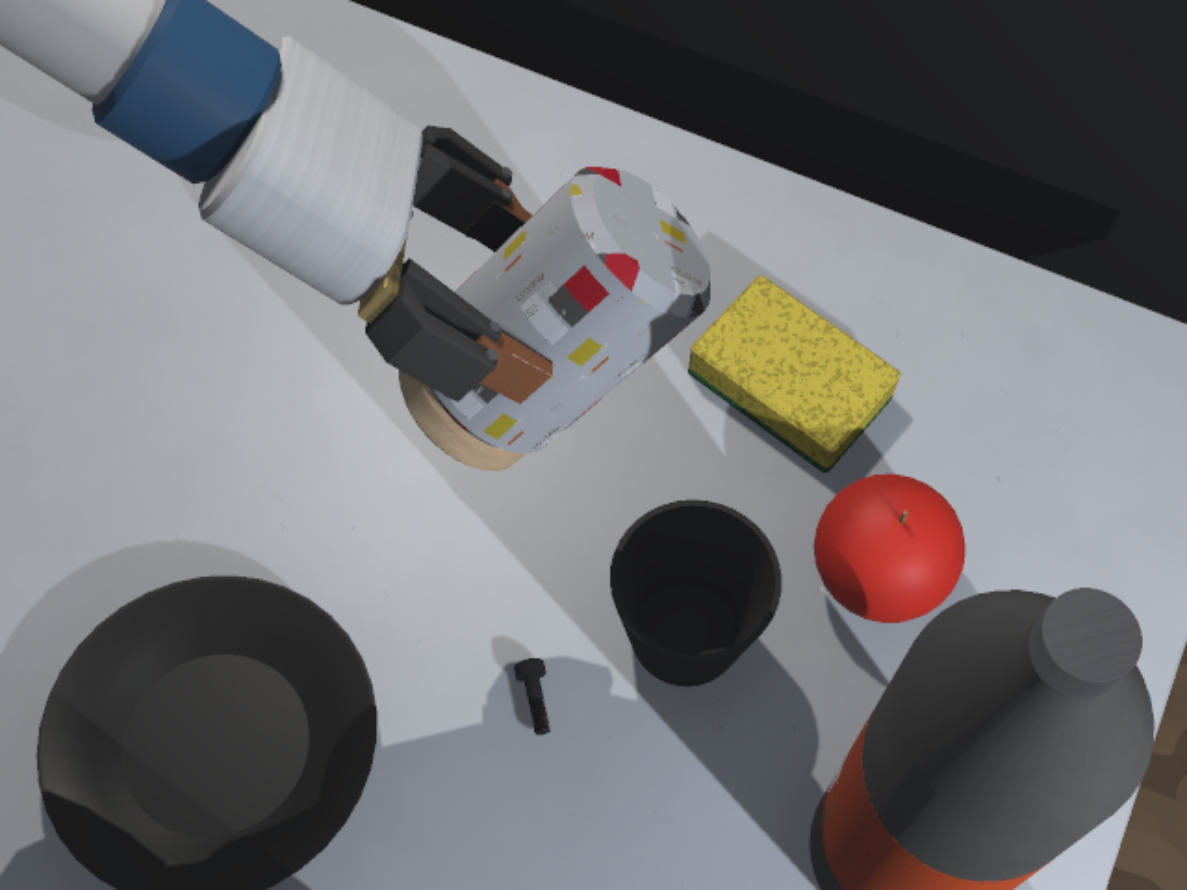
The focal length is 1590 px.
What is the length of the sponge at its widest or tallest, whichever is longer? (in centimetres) 9.9
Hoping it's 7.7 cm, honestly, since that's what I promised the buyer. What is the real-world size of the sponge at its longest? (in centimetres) 9.9
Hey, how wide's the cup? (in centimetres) 8.3
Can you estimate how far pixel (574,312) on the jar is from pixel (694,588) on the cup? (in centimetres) 26
